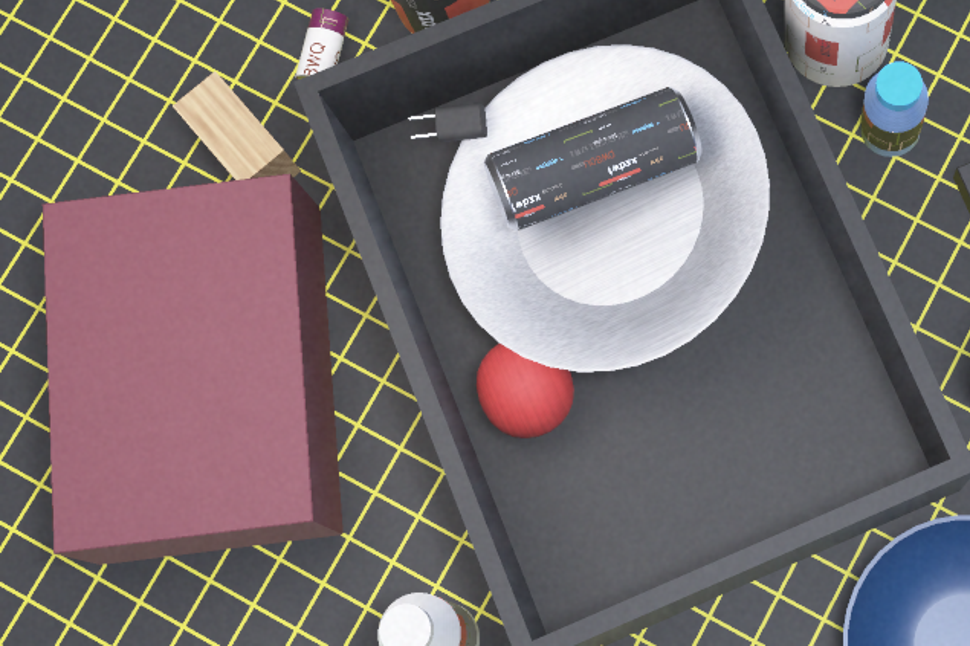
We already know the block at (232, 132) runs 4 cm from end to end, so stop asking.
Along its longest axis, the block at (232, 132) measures 4 cm.
